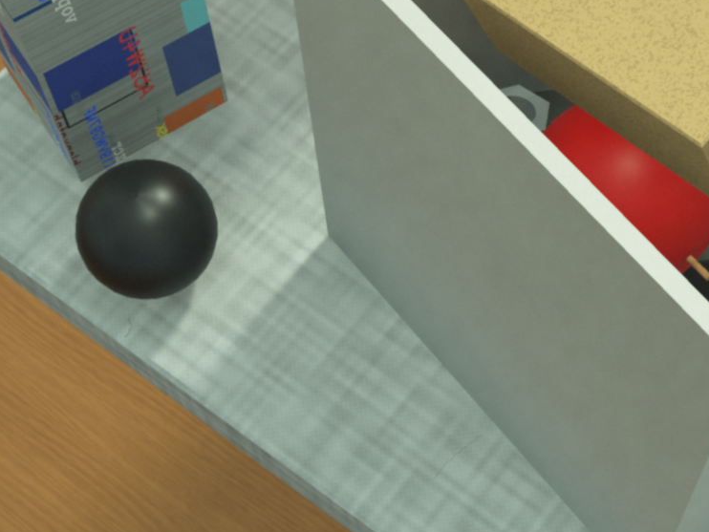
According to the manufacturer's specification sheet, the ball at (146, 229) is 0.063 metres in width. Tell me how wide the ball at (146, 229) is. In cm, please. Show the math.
Real size = 6.3 cm (as stated)
So the width is 6.3 cm.
